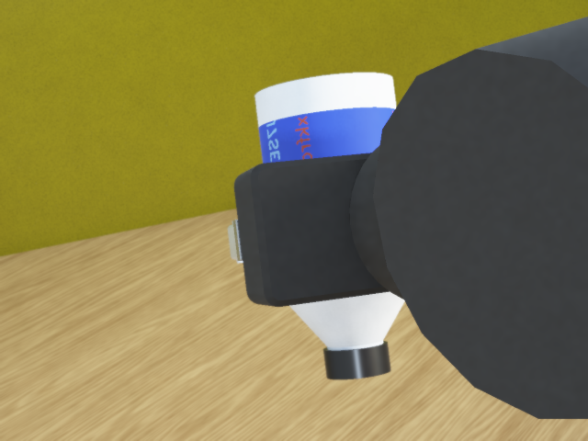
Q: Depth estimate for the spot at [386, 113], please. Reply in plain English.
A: The camera is 415 mm from the spot at [386, 113].
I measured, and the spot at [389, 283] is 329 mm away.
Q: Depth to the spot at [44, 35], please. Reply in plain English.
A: That's 2770 mm.
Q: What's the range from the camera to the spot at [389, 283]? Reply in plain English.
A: Based on your figure, 329 mm.
